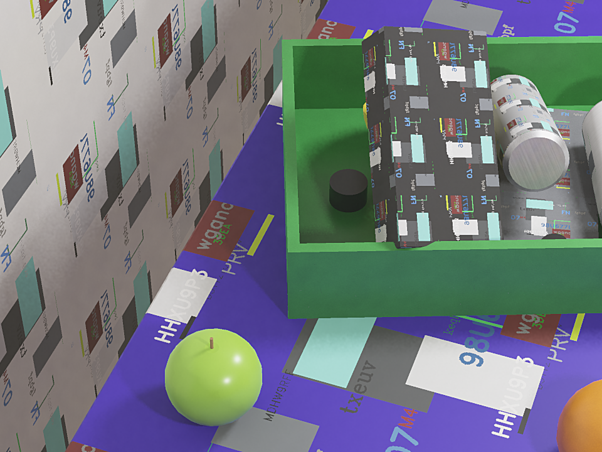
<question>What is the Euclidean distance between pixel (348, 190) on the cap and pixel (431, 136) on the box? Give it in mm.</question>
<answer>124 mm</answer>
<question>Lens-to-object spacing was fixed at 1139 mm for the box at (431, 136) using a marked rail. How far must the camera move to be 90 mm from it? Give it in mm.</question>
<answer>1049 mm</answer>
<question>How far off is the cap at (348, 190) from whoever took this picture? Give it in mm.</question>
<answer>1237 mm</answer>
